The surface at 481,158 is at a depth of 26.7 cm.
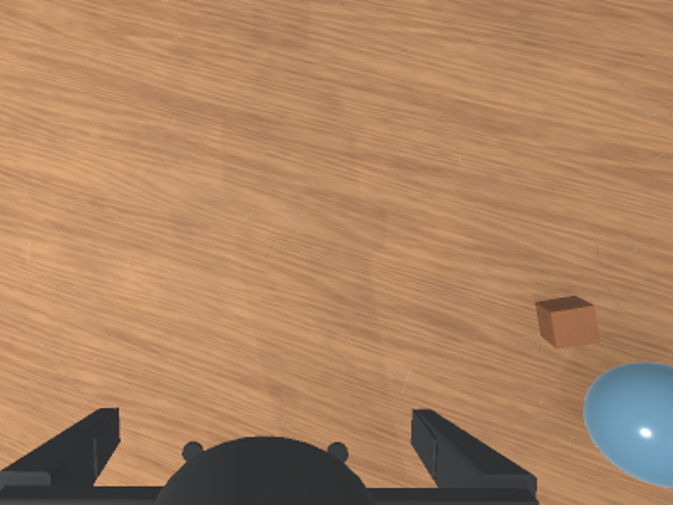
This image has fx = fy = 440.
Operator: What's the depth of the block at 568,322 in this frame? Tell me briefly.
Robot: 25.9 cm from the camera.
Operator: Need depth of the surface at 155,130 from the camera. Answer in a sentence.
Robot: The camera is 26.9 cm from the surface at 155,130.
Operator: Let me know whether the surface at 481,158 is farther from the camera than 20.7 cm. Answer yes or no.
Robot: yes
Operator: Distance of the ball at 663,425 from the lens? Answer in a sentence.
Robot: That's 23 cm.
